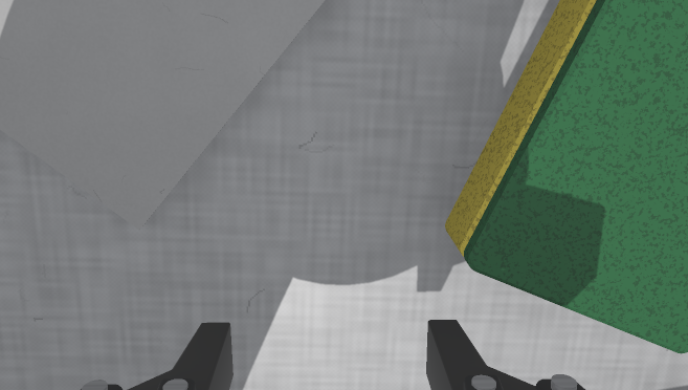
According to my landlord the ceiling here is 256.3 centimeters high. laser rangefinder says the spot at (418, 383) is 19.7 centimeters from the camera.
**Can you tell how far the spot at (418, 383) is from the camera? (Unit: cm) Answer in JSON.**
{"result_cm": 19.7}

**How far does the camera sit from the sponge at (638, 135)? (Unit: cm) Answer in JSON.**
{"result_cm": 14.3}

